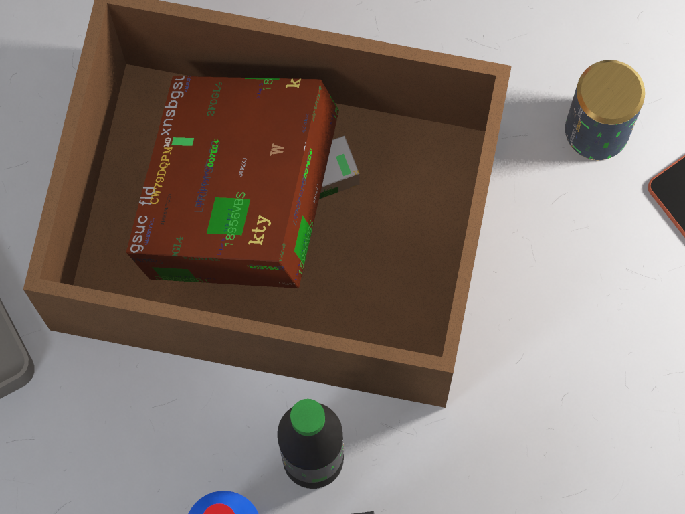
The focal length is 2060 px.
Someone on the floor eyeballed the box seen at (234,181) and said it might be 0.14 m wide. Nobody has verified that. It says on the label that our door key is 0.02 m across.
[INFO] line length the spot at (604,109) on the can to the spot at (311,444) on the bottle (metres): 0.44
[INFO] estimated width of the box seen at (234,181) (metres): 0.17
